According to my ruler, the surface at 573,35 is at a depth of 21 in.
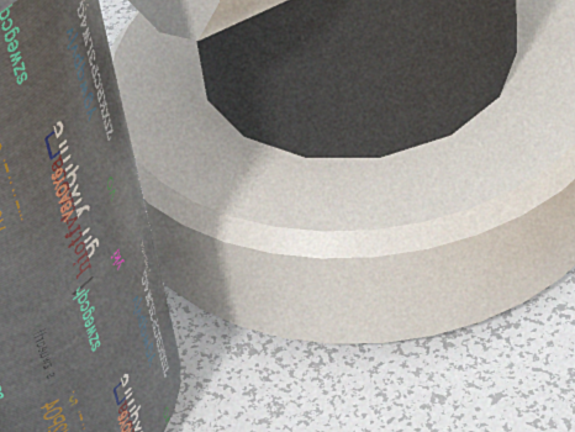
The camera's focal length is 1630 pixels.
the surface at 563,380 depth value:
19.4 in
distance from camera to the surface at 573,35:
21 in
